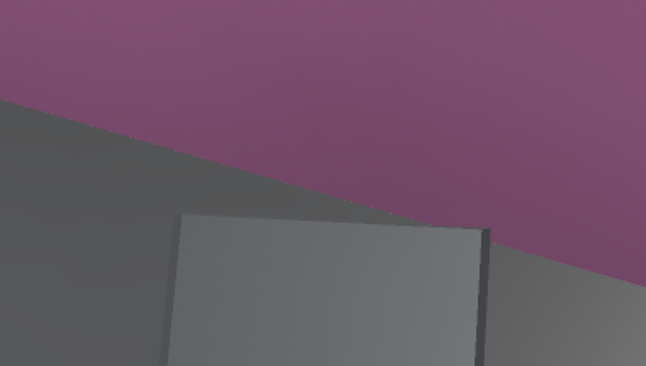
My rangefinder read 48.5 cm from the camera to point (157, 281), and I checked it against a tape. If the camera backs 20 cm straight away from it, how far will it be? Going by the figure you gave, it's 68.5 cm.
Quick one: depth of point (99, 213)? 49 cm from the camera.
